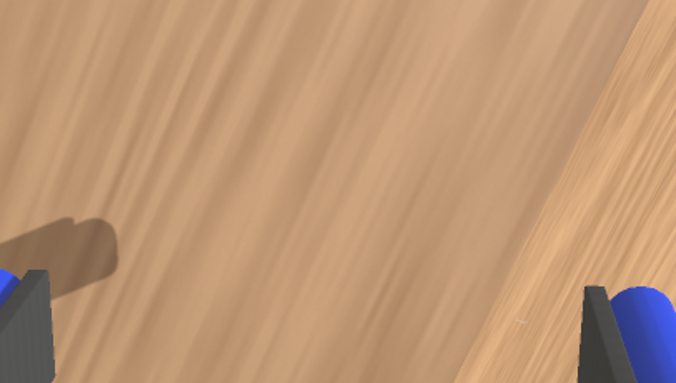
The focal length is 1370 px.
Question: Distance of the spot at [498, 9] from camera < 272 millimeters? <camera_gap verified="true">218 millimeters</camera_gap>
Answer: Yes

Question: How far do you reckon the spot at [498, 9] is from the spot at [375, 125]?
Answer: About 28 millimeters

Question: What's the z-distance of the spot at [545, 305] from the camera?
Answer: About 233 millimeters

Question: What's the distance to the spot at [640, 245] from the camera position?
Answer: About 229 millimeters

